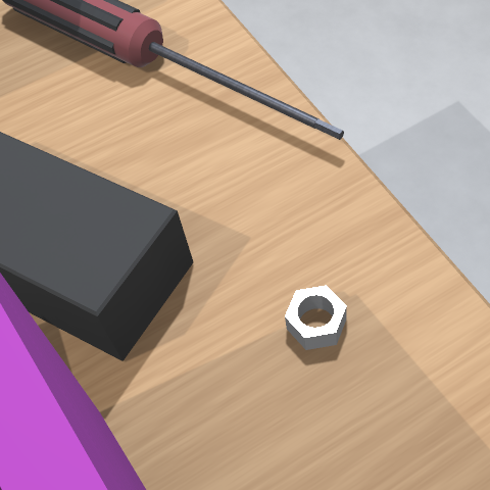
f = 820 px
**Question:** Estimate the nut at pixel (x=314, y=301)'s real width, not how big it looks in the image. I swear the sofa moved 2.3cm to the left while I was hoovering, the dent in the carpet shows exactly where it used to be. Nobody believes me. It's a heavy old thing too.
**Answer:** Looks like 1.8cm.

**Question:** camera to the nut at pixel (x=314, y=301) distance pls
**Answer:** About 24.8cm from the camera.

